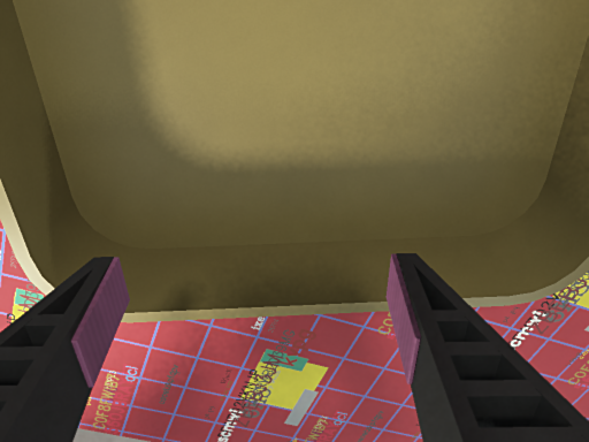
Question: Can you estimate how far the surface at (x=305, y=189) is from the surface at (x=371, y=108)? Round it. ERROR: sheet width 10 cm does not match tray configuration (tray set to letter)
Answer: 6 cm

